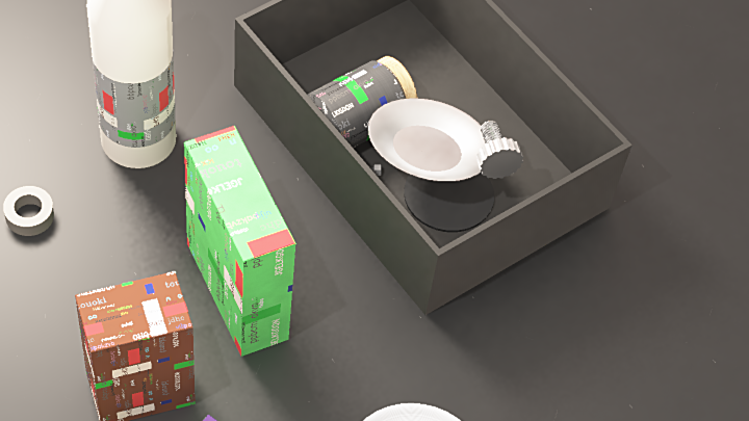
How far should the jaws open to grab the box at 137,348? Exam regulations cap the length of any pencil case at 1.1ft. 0.4ft
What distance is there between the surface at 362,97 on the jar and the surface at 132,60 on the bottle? 0.9ft
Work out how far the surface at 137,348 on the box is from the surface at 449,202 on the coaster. 1.5ft
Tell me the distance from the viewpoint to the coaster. 6ft
